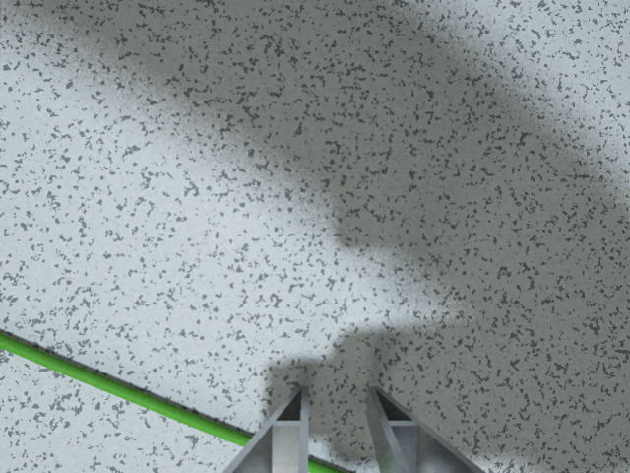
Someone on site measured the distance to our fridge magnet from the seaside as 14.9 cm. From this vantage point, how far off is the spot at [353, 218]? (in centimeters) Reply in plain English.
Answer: The spot at [353, 218] sits 12.9 cm from the camera.
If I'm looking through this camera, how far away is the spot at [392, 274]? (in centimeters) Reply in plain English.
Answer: The depth of the spot at [392, 274] is 12.9 cm.
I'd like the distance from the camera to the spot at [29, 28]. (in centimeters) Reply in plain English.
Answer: The z-distance from the camera to the spot at [29, 28] is 12.2 cm.
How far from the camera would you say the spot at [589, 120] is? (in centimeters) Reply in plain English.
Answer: The spot at [589, 120] has a depth from the camera of 14 cm.
